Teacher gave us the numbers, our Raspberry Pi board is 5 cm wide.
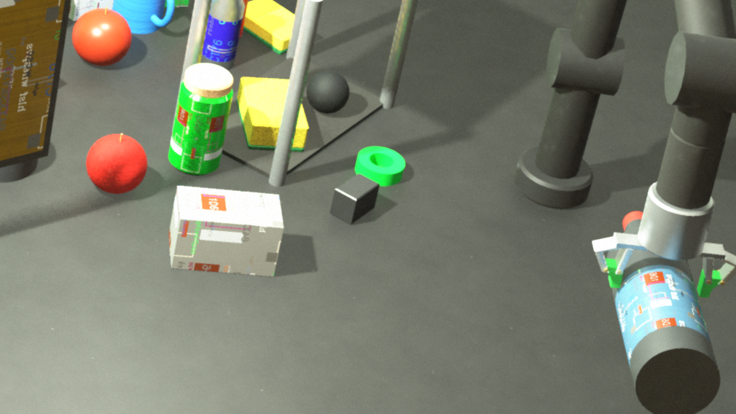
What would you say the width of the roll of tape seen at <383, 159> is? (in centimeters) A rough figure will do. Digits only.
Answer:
6
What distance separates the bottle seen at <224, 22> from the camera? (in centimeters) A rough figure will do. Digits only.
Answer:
335
